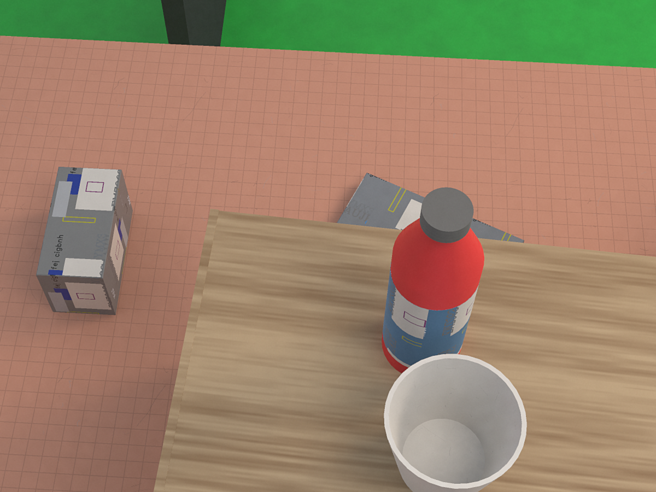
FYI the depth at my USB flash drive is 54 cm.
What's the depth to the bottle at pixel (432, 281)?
The distance from the camera to the bottle at pixel (432, 281) is 66 cm.

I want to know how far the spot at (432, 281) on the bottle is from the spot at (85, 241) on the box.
The direct distance between the spot at (432, 281) on the bottle and the spot at (85, 241) on the box works out to 48 cm.

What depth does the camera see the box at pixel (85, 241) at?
The depth of the box at pixel (85, 241) is 104.1 cm.

